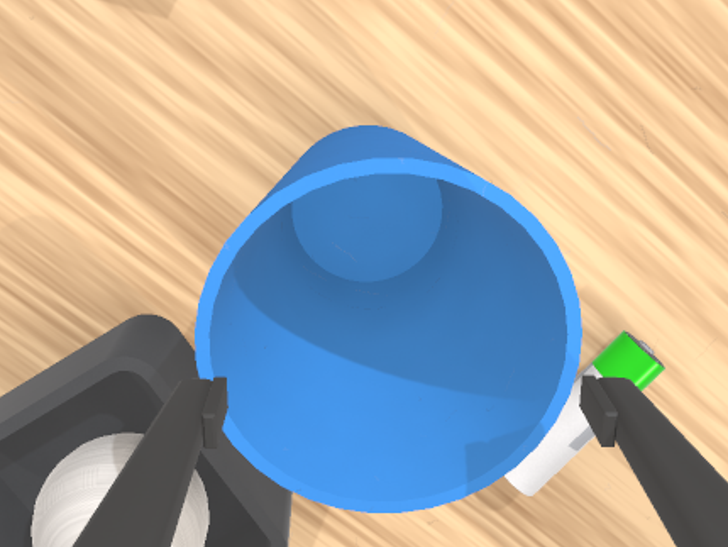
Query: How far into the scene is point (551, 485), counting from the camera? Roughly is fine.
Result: 31cm
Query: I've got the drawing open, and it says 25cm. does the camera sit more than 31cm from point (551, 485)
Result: no
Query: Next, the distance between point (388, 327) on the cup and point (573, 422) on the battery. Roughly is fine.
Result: 6cm
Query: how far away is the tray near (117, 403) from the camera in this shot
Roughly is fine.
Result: 23cm
